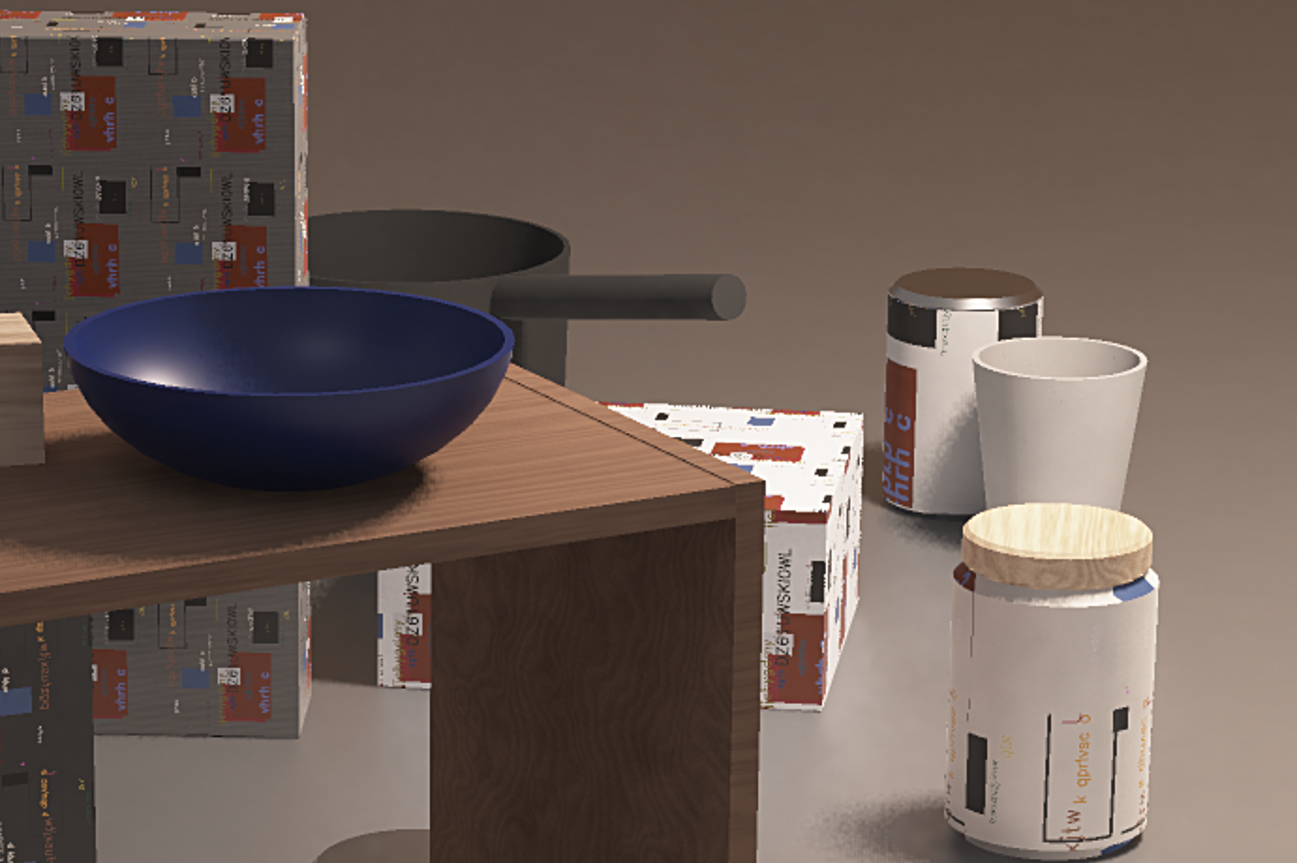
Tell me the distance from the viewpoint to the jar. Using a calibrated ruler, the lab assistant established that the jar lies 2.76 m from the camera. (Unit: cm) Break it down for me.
Depth = 276.0 cm, as given
No estimate is needed, so the answer is 276.0 cm.
